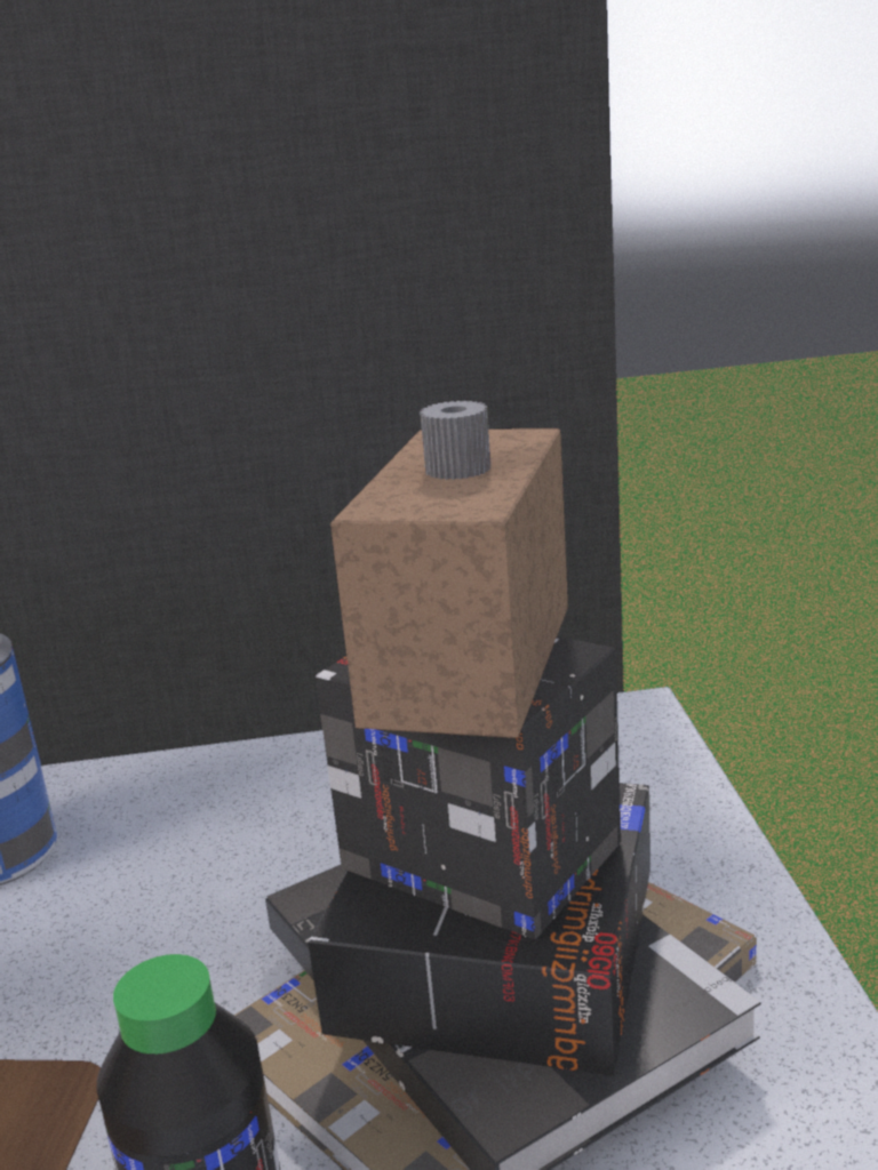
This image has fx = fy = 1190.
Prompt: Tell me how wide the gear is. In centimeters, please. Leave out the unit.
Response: 2.2

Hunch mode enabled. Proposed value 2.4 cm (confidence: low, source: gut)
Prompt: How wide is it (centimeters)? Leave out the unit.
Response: 2.2

